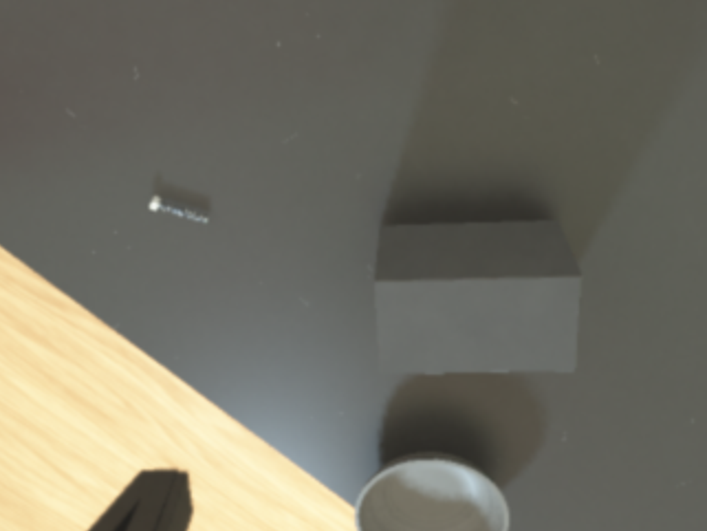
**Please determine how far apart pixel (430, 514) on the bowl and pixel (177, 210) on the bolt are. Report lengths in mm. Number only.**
298

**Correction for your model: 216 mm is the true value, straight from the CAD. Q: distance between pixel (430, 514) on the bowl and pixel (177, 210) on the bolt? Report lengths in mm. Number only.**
216

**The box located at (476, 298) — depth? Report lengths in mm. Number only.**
298

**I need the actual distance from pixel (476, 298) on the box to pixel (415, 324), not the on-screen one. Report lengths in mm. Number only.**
27

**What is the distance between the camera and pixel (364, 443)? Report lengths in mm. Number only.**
404

